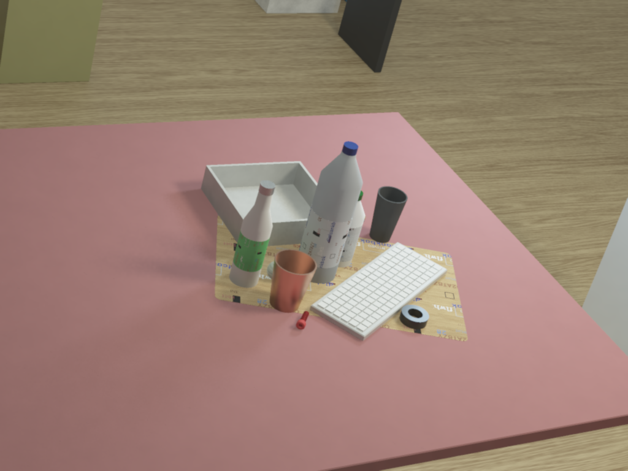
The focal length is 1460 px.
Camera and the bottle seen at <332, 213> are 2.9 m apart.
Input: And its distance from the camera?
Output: 2.9 m
